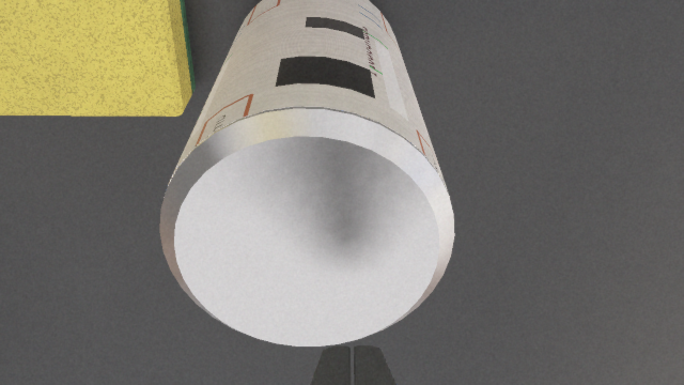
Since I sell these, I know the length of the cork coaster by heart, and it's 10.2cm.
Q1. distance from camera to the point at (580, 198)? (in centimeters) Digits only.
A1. 26.4

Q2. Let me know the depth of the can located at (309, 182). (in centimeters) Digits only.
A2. 11.4

